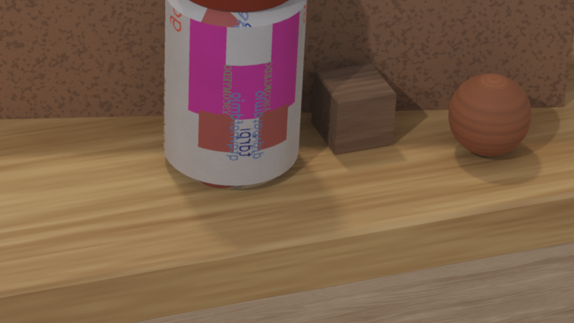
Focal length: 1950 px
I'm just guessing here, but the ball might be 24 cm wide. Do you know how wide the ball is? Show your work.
Distance from the camera: about 92.6 cm
Edges: (448, 114), (531, 114)
Size in pixels = 531 - 448 = 83 px
True size = distance from the camera * size in pixels / focal length = 92.6 * 83 / 1950 = 3.9 cm
